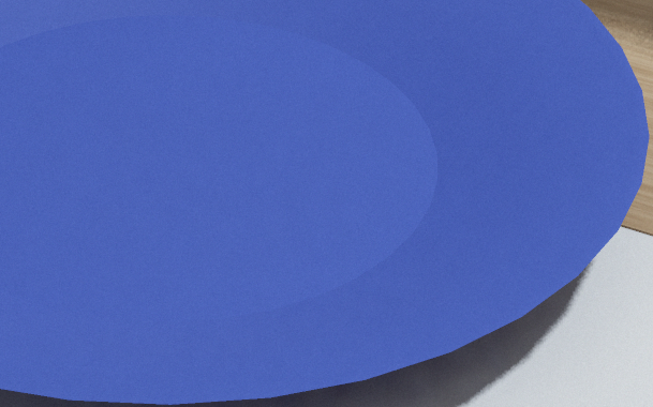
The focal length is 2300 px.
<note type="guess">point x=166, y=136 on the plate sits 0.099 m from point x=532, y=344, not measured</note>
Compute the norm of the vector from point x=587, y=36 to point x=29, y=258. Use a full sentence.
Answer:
The Euclidean distance from point x=587, y=36 to point x=29, y=258 measures 0.152 m.
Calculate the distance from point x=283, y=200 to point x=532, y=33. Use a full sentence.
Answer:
The 3D distance between point x=283, y=200 and point x=532, y=33 comes to 0.086 m.
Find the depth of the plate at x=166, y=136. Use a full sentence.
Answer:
Measured from the camera, the plate at x=166, y=136 is 0.559 m away.
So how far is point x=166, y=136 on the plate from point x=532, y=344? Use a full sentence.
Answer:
The distance from point x=166, y=136 on the plate to point x=532, y=344 is 0.11 m.
